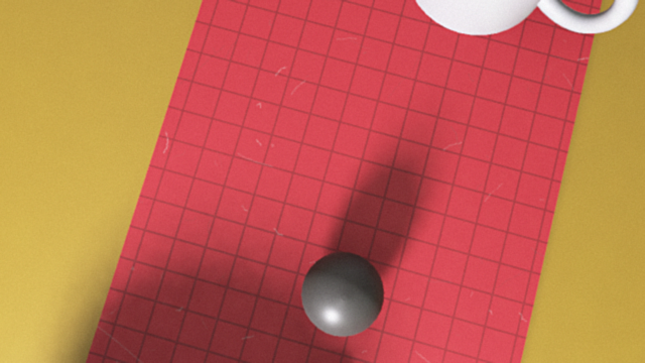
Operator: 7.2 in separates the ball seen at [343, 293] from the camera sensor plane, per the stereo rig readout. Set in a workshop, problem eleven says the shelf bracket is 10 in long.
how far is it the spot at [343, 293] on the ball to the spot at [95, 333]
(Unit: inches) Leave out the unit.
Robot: 4.4
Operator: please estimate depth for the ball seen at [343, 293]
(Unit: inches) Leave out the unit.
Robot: 7.2
